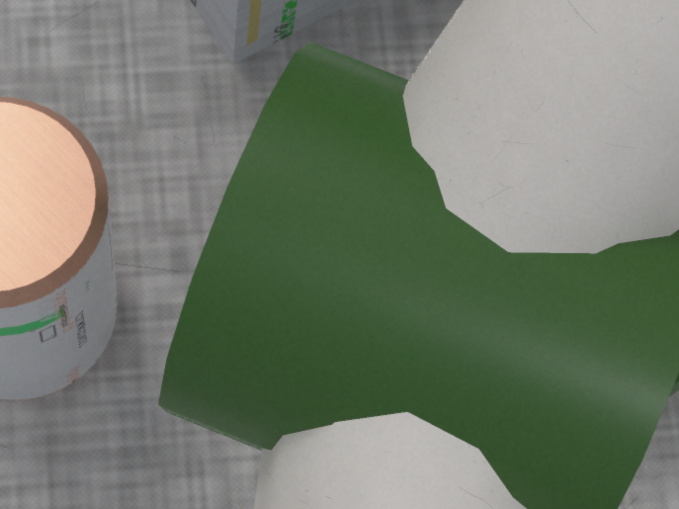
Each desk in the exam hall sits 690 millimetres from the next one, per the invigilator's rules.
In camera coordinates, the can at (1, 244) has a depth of 548 millimetres.
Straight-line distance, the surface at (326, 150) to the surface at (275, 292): 32 millimetres.
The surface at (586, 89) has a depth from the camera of 350 millimetres.
